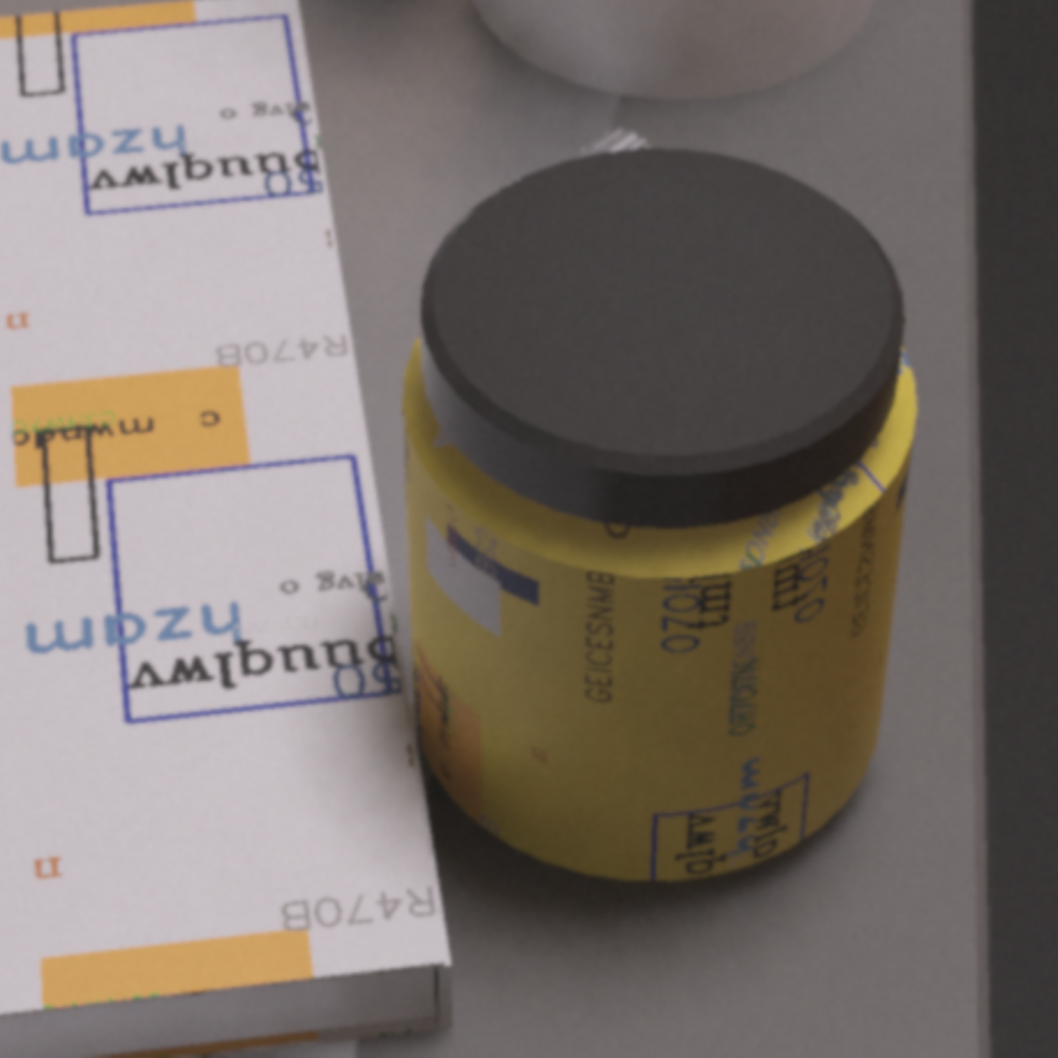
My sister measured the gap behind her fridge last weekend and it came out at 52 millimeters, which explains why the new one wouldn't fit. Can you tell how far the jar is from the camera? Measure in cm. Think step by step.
Physical span: about 7.6 cm
Edge pixels: (407, 513), (904, 513)
Span in the image = 904 - 407 = 497 px
Focal length: about 3320 px
Depth = focal length * physical span / span in the image = 3320 * 7.6 / 497 = 50.8 cm
